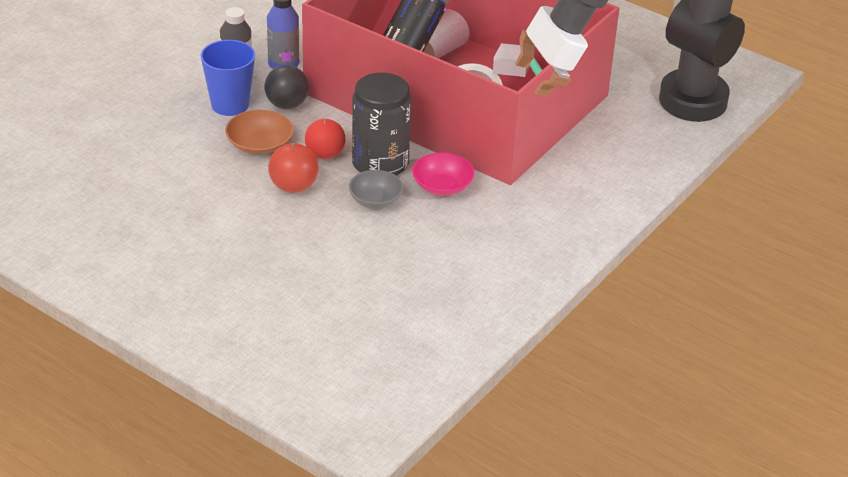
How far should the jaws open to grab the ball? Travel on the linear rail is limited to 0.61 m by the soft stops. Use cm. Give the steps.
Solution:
Distance ≈ 265.9 cm
Edges: (264, 87), (308, 87)
Size in pixels = 308 − 264 = 44 px
Focal length ≈ 1680 px
True size = distance × size in pixels / focal length = 265.9 × 44 / 1680 = 7.0 cm
